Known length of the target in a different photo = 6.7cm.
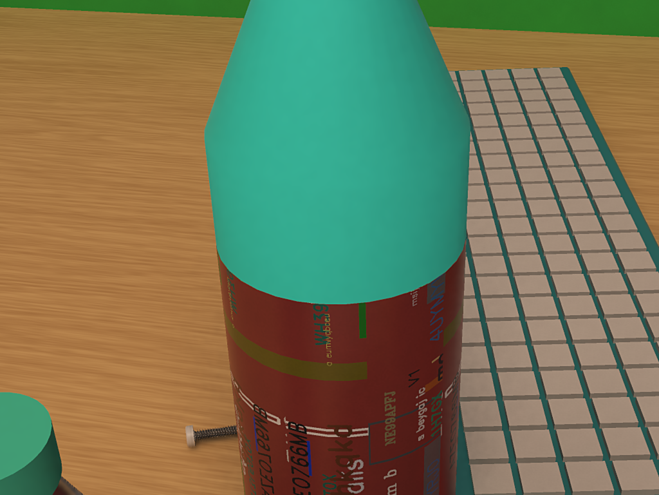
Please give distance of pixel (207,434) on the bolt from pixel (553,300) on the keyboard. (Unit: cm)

~18.4cm

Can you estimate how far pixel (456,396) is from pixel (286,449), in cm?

Somewhere around 5.8cm.

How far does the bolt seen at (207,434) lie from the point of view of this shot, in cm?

That's 45.3cm.

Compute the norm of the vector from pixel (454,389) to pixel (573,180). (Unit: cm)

That's roughly 31cm.

